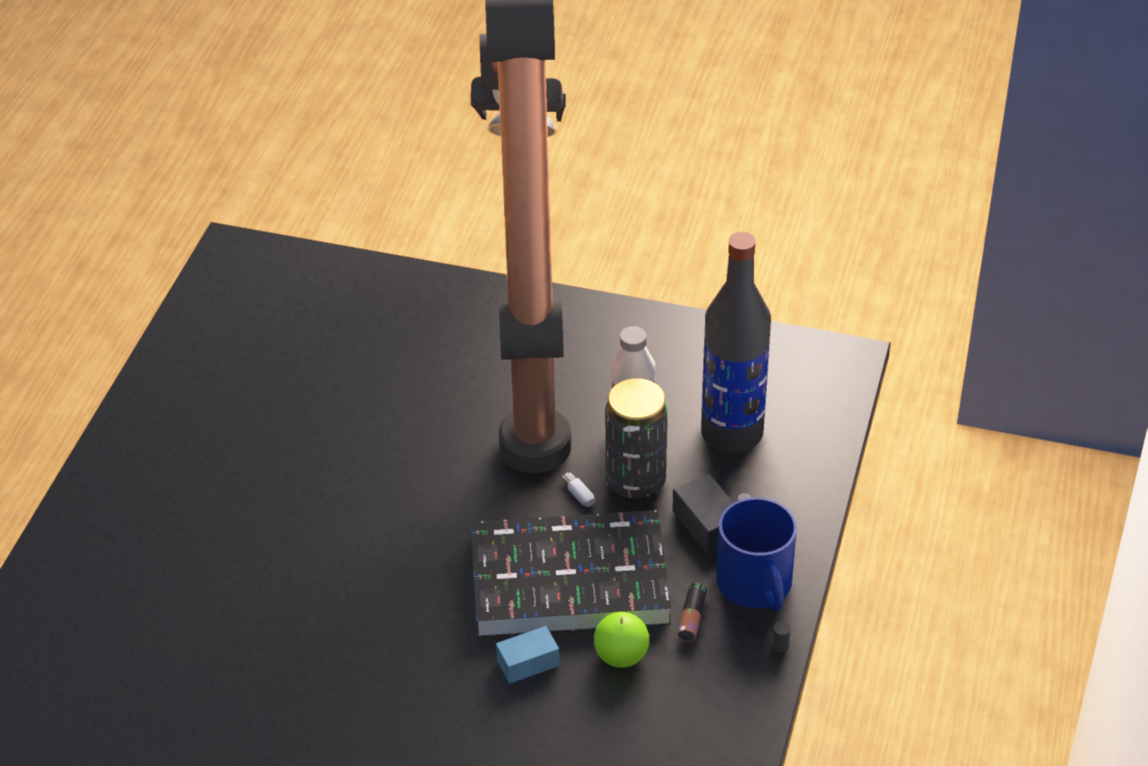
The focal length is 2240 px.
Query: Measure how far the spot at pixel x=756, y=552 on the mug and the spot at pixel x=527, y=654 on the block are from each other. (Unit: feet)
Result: 1 foot
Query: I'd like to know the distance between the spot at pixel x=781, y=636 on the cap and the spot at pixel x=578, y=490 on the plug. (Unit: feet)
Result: 1.1 feet
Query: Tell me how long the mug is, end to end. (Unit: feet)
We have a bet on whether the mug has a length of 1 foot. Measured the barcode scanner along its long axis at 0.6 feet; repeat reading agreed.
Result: 0.4 feet
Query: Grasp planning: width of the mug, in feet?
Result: 0.3 feet
